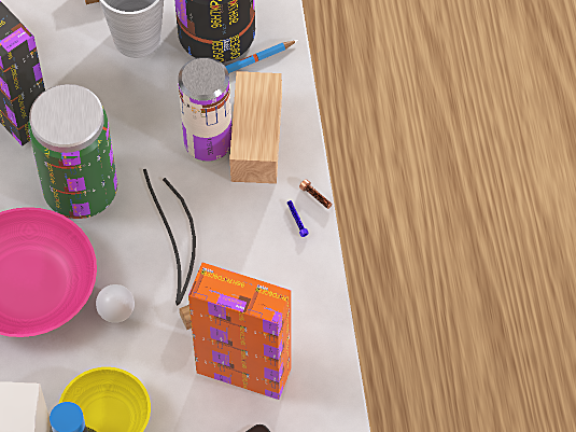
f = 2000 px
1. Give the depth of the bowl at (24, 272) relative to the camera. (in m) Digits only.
2.1
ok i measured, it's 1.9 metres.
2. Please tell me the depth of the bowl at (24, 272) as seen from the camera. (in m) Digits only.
1.9
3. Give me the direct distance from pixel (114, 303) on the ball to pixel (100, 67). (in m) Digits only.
0.3
